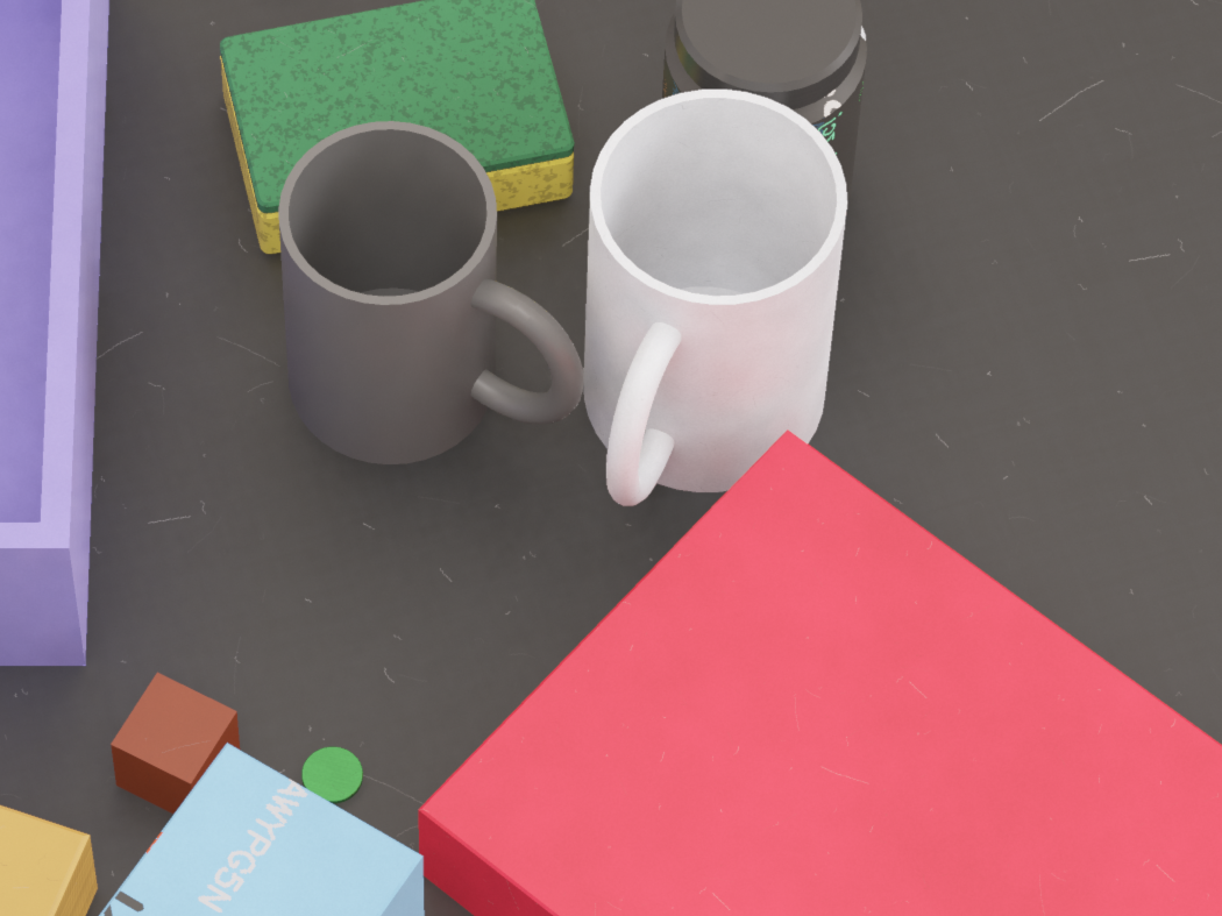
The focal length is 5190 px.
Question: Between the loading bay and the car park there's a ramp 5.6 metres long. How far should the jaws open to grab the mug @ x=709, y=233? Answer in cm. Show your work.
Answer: Depth ~ 158.6 cm
Opposite edges: (586, 294), (835, 303)
Size in pixels = sqrt((835 - 586)**2 + (303 - 294)**2) = 249 px
Physical size = depth * size in pixels / focal length = 158.6 * 249 / 5190 = 7.6 cm
